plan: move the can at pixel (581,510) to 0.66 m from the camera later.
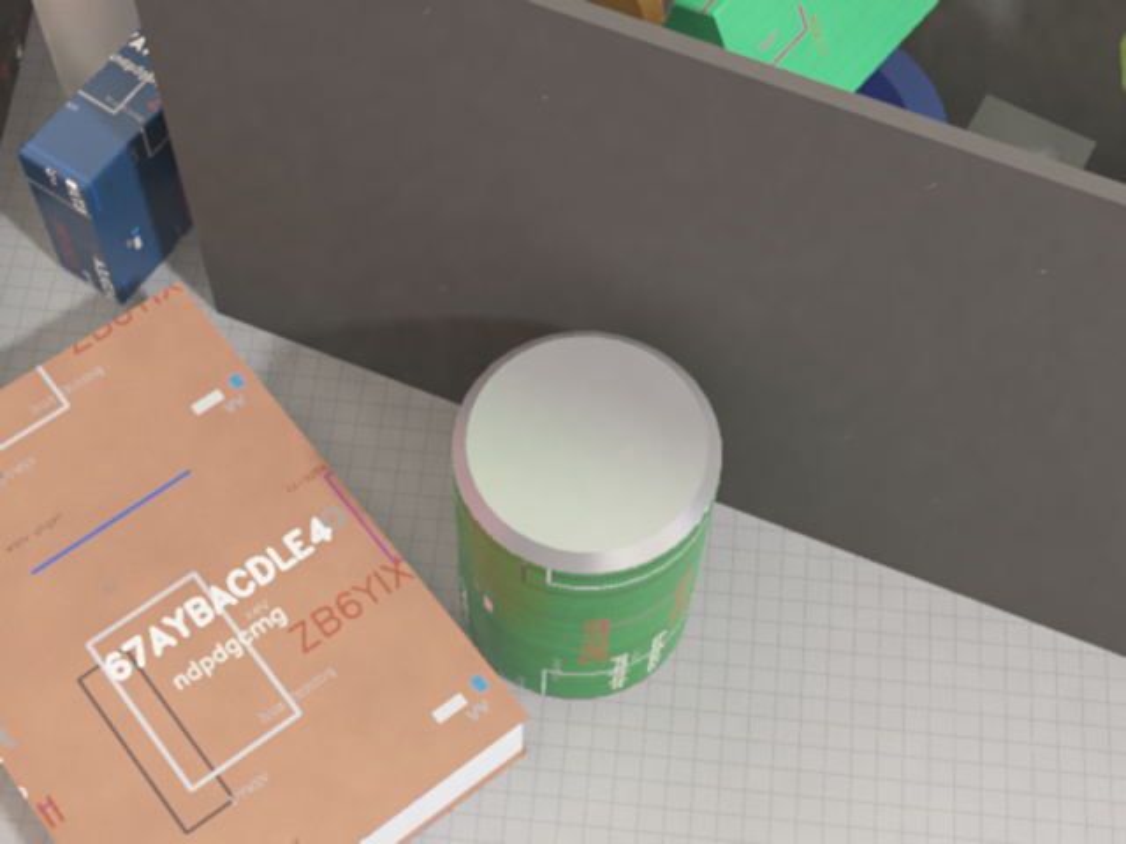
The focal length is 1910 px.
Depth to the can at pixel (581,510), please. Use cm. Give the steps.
Physical size ≈ 7.0 cm
Edge pixels: (456, 516), (709, 516)
Apparent size = 709 − 456 = 253 px
Depth = focal length × physical size / apparent size = 1910 × 7.0 / 253 = 52.8 cm
